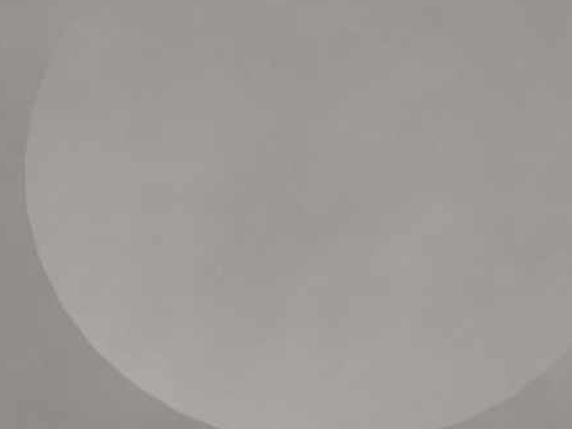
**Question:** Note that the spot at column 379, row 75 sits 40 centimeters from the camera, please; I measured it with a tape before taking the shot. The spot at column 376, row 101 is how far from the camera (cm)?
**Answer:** Depth: 39.7 centimetres.

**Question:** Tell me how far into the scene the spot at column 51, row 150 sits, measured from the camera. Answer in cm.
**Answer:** 39.7 centimetres from the camera.

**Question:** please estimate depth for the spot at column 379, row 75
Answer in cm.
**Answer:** From what you told me, 40 centimetres.

